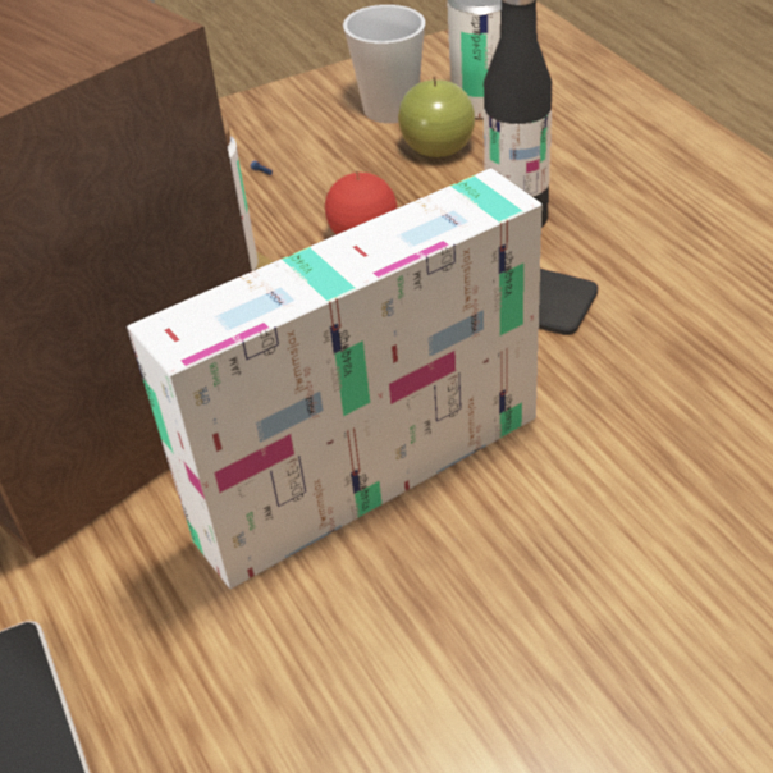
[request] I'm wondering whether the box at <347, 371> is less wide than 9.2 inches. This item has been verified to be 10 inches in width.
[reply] No
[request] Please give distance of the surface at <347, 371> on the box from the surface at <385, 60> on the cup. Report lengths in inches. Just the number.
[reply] 19.4
